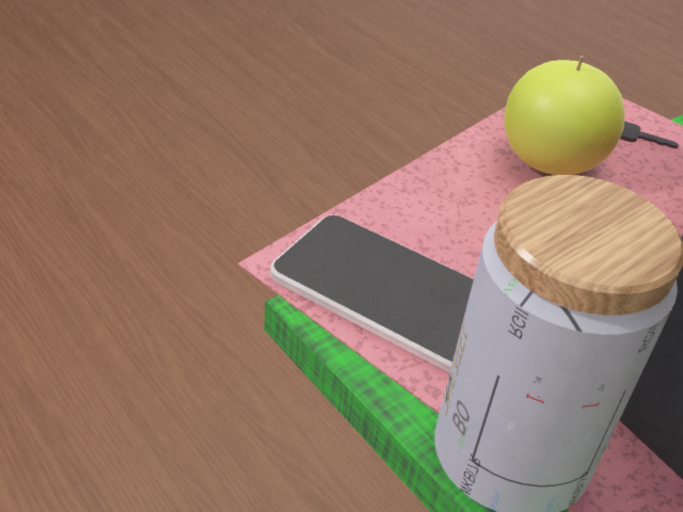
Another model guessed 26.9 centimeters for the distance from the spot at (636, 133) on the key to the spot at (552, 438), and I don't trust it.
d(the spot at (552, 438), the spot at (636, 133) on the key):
38.5 centimeters
